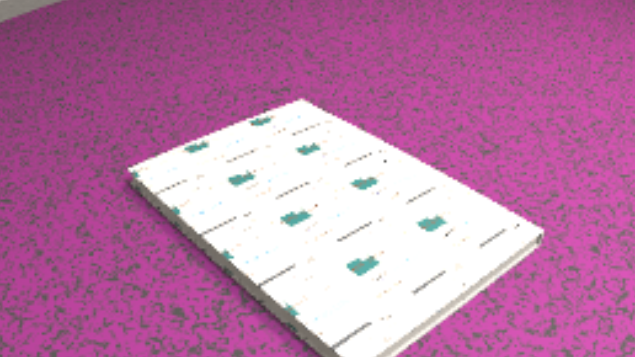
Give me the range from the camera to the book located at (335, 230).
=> 0.315 m.
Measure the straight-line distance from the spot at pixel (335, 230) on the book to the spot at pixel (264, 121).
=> 0.132 m.
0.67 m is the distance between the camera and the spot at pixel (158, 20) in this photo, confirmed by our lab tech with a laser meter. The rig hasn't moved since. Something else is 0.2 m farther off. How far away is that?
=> 0.87 m.
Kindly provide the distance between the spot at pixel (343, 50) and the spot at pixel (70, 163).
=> 0.282 m.
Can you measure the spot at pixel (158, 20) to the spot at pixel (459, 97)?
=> 0.371 m.
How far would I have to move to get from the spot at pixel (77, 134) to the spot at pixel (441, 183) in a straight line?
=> 0.277 m.
